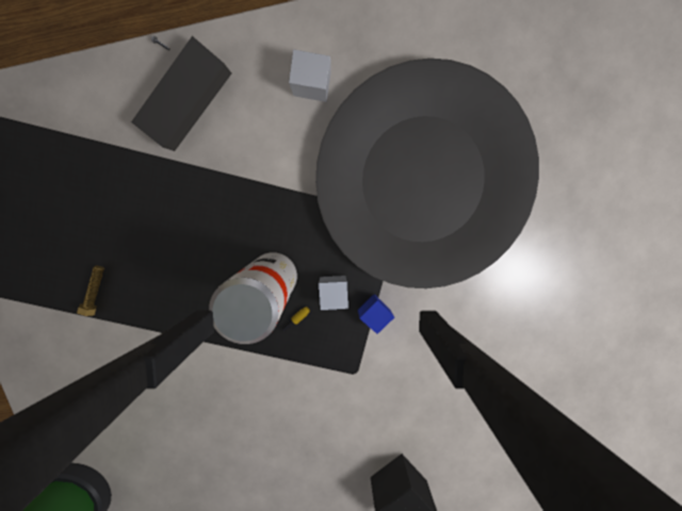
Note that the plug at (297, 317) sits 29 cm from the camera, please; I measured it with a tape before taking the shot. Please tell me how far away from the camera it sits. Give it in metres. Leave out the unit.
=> 0.29
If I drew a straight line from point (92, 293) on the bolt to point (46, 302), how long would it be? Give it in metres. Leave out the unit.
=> 0.05
